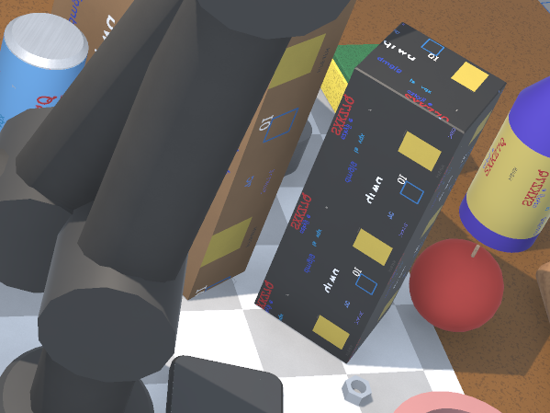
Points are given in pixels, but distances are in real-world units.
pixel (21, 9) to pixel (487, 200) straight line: 38.6 cm
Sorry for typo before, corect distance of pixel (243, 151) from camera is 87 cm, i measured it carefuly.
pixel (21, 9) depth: 112.6 cm
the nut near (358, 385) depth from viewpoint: 94.7 cm
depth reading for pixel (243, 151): 87 cm
